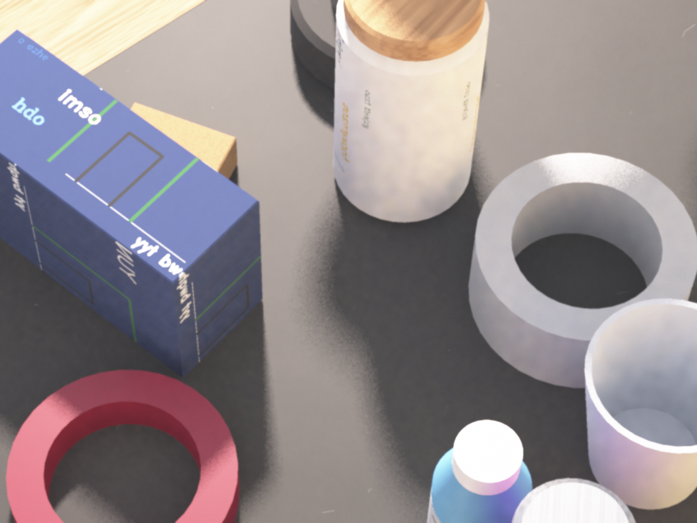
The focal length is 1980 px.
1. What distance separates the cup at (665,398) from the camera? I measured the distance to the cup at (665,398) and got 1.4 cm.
About 99.2 cm, going by the photo. Is 1.4 cm a typo?
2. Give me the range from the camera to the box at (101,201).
Roughly 95.5 cm
